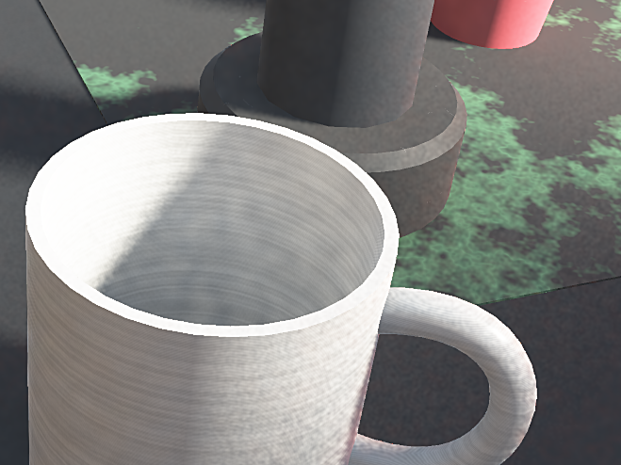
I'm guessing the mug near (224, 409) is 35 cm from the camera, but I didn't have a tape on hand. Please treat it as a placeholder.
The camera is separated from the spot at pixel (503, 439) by 27 cm.
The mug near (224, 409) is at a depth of 24 cm.
